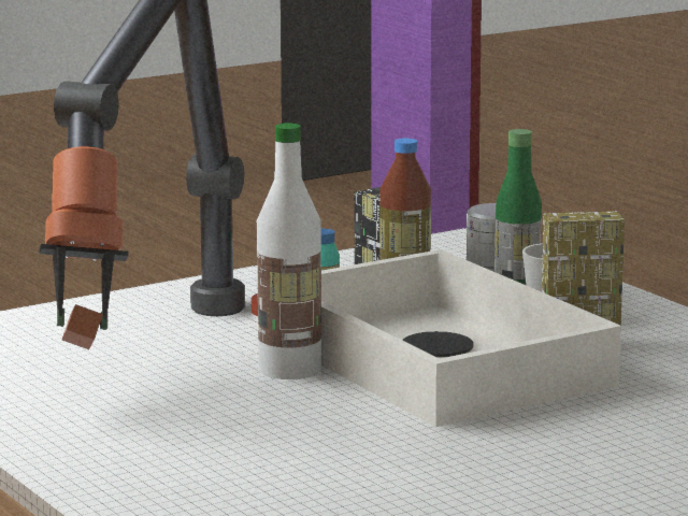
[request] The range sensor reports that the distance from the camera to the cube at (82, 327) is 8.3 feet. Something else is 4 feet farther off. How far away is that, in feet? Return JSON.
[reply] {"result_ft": 12.3}
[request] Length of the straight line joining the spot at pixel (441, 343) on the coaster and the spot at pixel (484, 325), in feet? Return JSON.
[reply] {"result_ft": 0.3}
